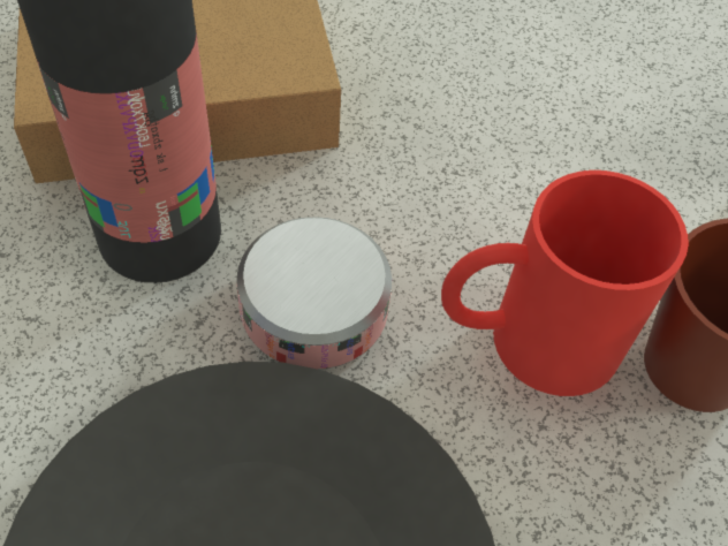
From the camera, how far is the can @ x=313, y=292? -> 46.2 centimetres
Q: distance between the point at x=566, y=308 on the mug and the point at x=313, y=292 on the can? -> 13.1 centimetres
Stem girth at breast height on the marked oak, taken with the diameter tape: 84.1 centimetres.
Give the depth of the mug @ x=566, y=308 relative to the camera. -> 41.2 centimetres
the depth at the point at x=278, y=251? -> 47.6 centimetres
